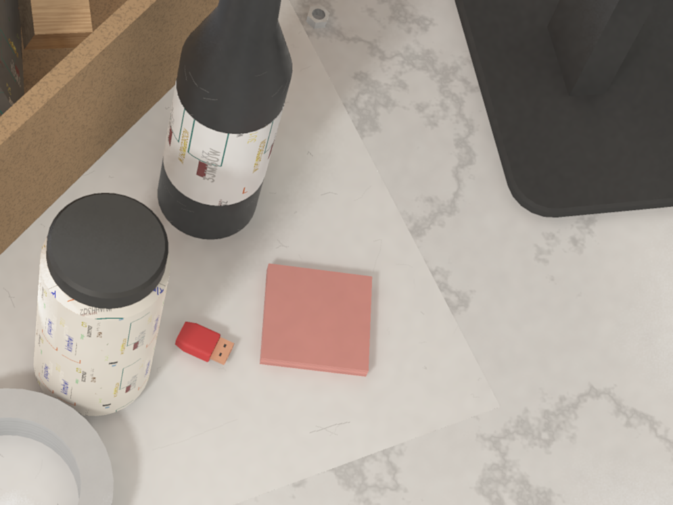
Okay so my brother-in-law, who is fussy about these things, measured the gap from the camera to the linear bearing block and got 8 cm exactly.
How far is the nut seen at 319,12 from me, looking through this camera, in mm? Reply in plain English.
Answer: 1117 mm.
